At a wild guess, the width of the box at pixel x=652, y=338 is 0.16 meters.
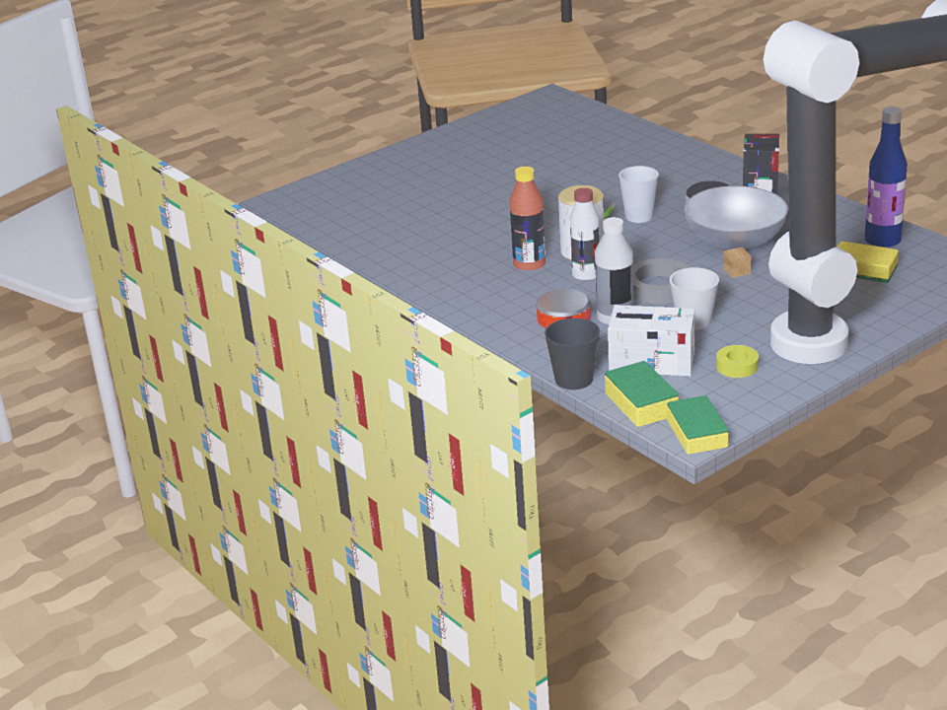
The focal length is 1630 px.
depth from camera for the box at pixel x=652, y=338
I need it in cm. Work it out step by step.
Physical size ≈ 8.7 cm
Endpoints: (650, 364), (652, 307)
Apparent size = √((652 - 650)² + (364 - 307)²) = 57 px
Depth = focal length × physical size / apparent size = 1630 × 8.7 / 57 = 248.8 cm
